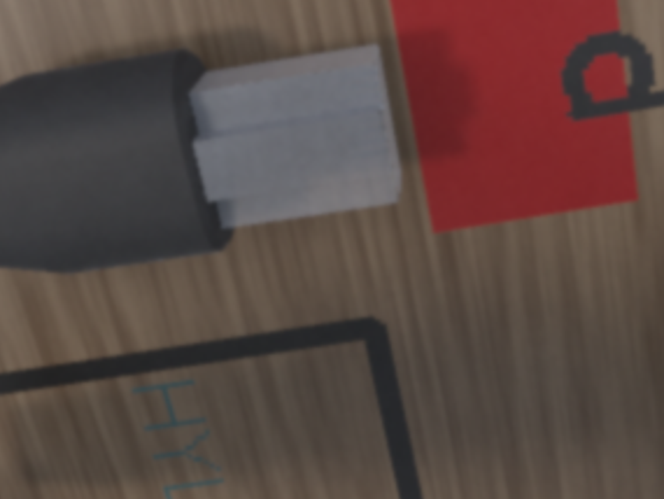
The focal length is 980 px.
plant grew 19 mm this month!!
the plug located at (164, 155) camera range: 76 mm
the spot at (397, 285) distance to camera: 92 mm
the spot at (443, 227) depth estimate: 90 mm
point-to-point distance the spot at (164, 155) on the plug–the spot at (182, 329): 25 mm
